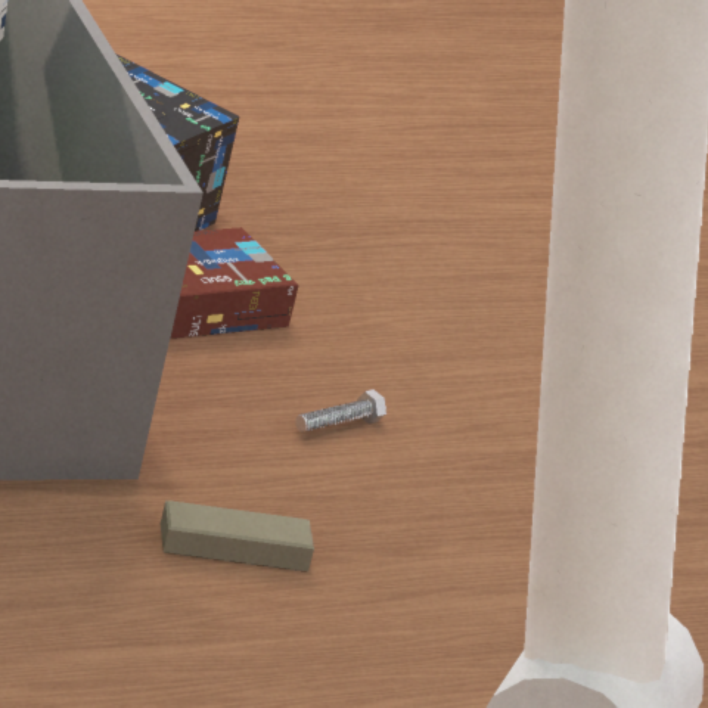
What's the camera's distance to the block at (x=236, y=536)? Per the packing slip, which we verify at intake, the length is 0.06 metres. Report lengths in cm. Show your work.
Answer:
Actual size = 6.0 cm (from the question)
Opposite edges: (161, 526), (313, 546)
Size in the image = sqrt((313 - 161)^2 + (546 - 526)^2) = 153 px
Focal length: about 3650 px
Distance = focal length * actual size / size in the image = 3650 * 6.0 / 153 = 143.1 cm
